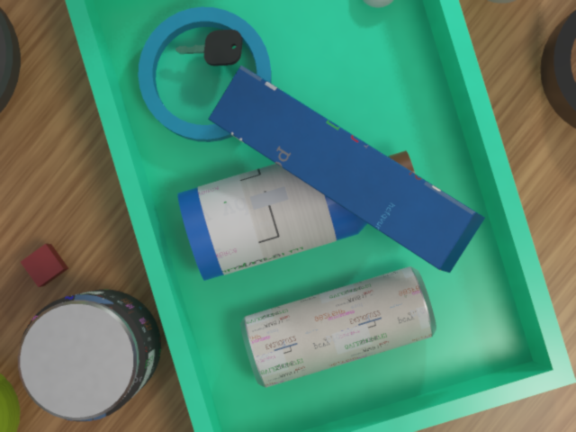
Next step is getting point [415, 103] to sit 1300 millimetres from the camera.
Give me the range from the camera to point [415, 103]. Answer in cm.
94.8
